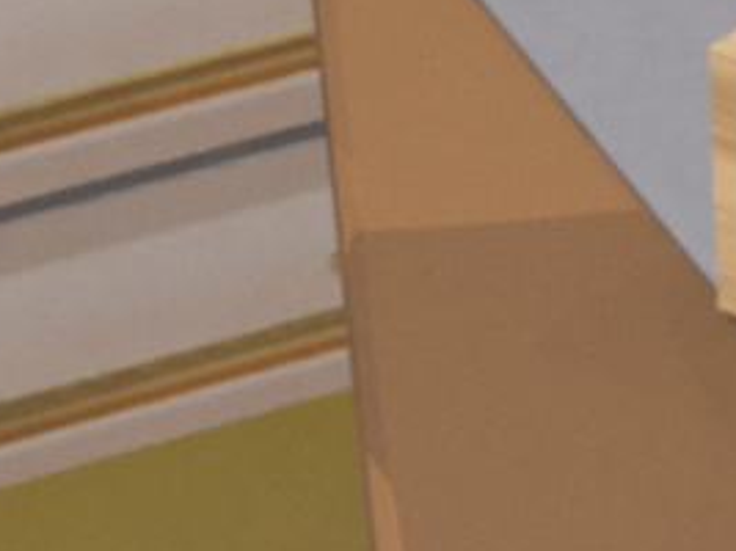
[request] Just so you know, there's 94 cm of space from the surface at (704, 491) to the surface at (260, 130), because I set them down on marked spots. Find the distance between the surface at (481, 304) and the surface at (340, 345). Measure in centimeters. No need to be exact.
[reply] 92
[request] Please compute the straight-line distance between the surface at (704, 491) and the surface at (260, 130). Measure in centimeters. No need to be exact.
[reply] 94
